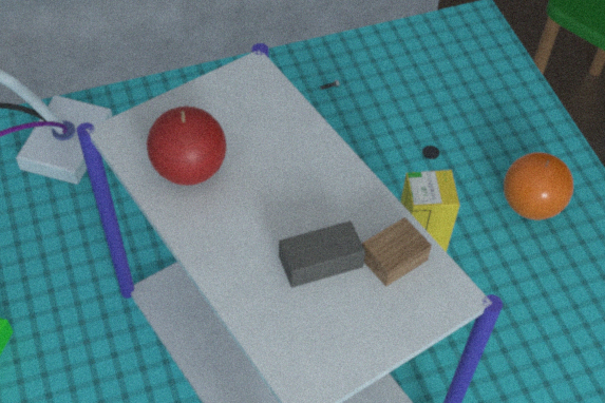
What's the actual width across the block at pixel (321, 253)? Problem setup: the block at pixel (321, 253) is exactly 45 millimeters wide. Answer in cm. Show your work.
True size = 4.5 cm (as stated)
There's nothing to calculate: the width is 4.5 cm.
